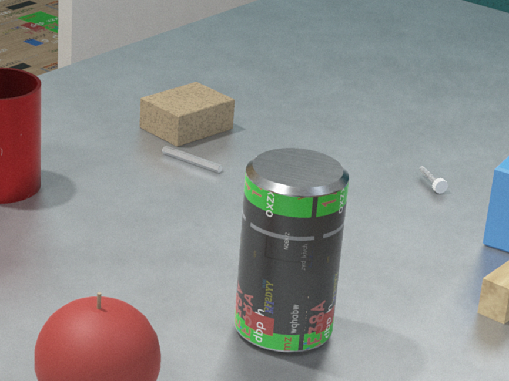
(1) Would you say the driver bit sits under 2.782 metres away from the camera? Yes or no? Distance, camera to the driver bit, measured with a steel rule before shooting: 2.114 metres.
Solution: yes
